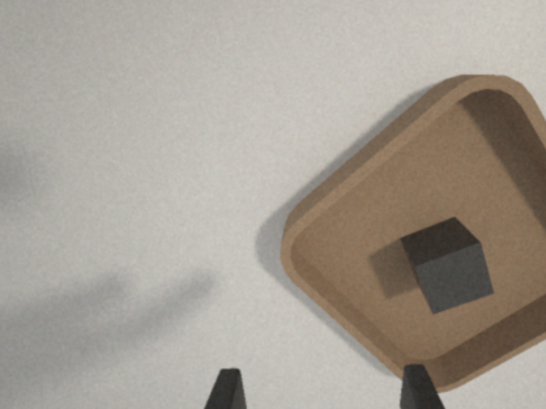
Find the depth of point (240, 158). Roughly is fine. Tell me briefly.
10 inches from the camera.
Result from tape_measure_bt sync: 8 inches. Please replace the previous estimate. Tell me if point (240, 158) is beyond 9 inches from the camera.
no
